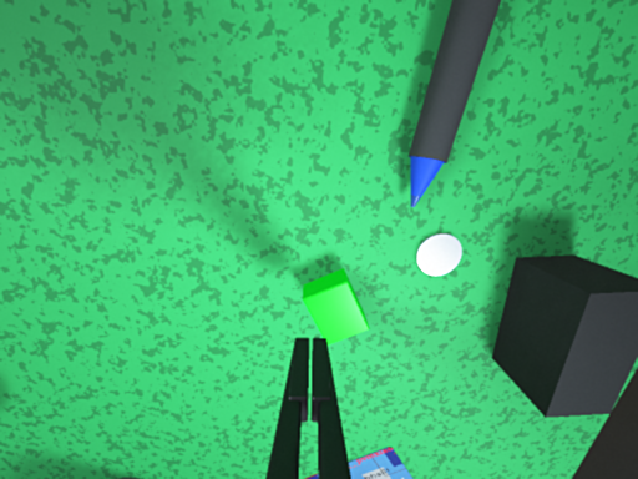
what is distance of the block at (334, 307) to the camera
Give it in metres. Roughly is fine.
Roughly 0.13 m

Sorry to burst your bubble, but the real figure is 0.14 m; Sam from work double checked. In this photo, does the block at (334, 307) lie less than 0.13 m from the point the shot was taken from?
No

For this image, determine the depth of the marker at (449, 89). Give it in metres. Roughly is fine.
Roughly 0.11 m

